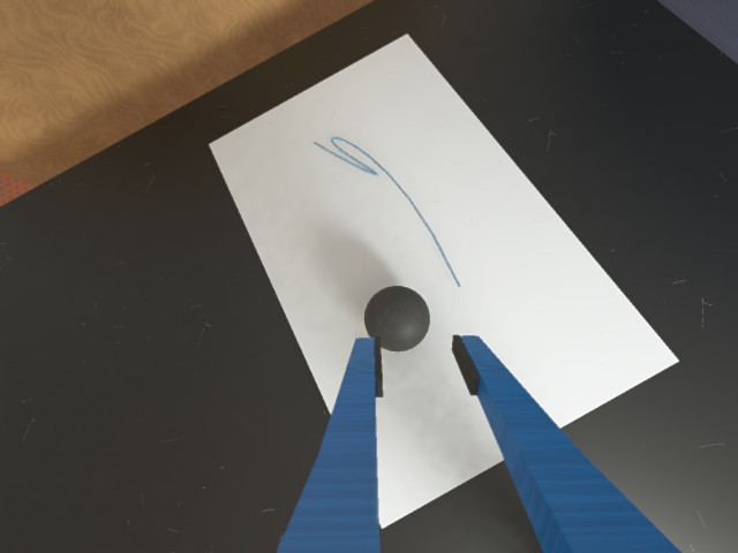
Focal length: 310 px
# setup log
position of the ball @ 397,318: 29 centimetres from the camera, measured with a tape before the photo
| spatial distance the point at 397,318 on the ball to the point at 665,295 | 29.2 centimetres |
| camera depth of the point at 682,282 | 32.8 centimetres |
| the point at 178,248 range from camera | 42.5 centimetres |
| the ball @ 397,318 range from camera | 29 centimetres |
